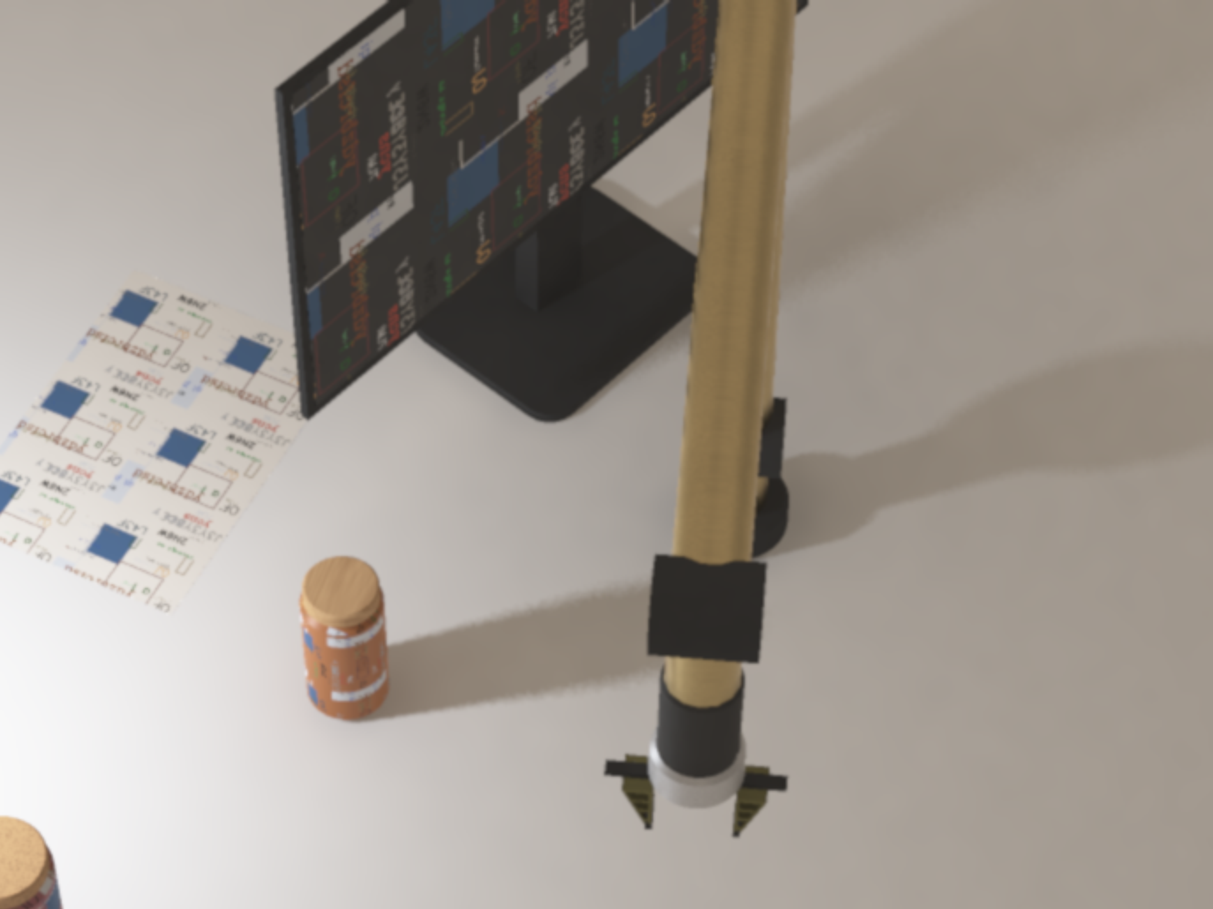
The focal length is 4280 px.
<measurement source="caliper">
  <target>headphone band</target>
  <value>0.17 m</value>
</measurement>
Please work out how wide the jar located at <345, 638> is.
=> 0.06 m.
